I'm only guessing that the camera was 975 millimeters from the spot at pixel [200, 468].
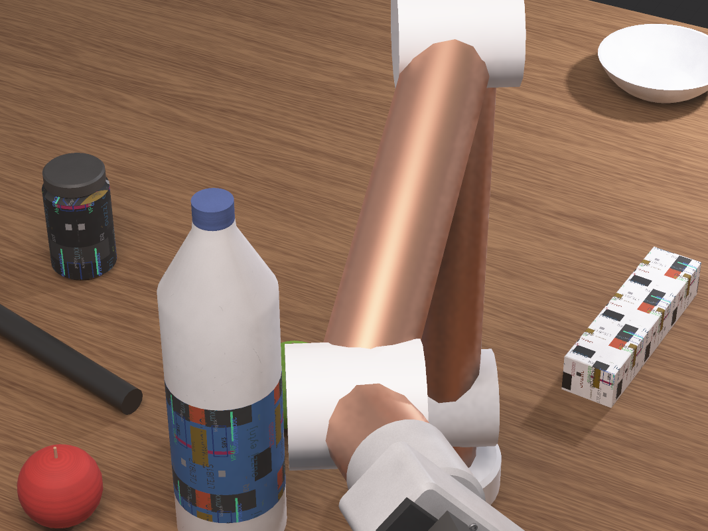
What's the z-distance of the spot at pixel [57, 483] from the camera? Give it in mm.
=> 1386 millimeters
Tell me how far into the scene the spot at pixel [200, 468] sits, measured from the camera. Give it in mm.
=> 1343 millimeters
